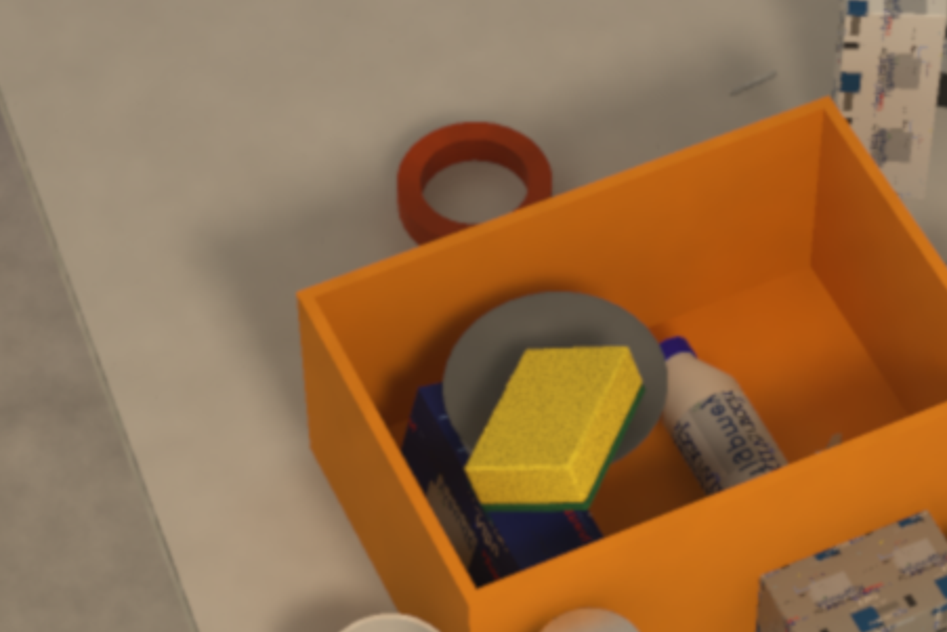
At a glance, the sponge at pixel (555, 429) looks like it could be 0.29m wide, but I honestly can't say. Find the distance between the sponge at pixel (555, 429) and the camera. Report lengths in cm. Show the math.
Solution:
Physical size ≈ 8.1 cm
Edge pixels: (501, 401), (612, 457)
Size in the image = sqrt((612 - 501)^2 + (457 - 401)^2) = 124 px
Focal length ≈ 3740 px
Depth = focal length * physical size / size in the image = 3740 * 8.1 / 124 = 244.3 cm
